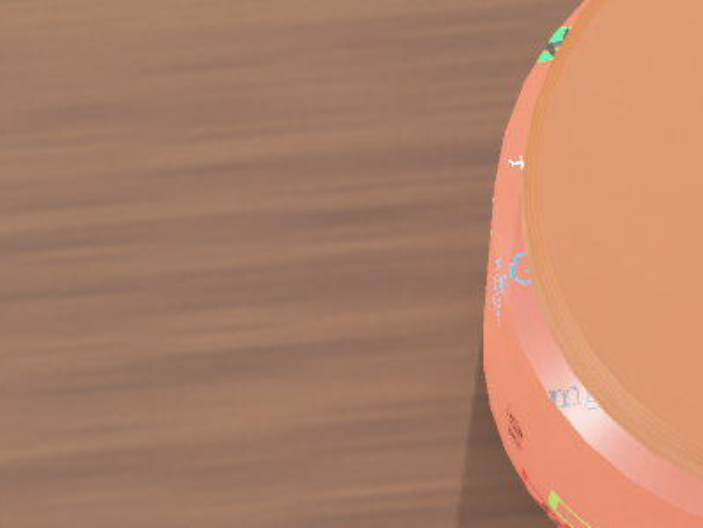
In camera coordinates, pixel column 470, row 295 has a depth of 52.2cm.
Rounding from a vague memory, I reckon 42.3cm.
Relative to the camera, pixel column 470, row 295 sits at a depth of 52.2cm.
